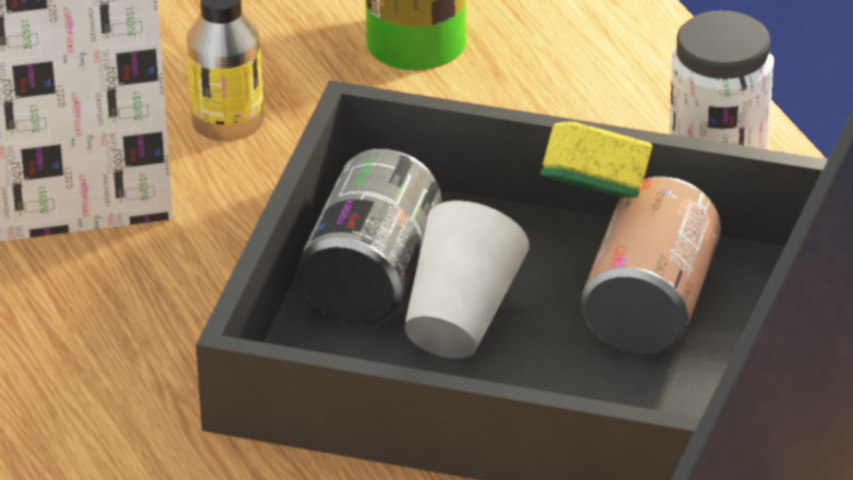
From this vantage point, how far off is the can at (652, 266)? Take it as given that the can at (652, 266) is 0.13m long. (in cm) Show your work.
True size ≈ 13.0 cm (as stated)
Edge pixels: (620, 349), (682, 182)
Size in the image = √((682 - 620)² + (349 - 182)²) = 178 px
Focal length ≈ 3780 px
Distance = focal length × true size / size in the image = 3780 × 13.0 / 178 = 276.1 cm
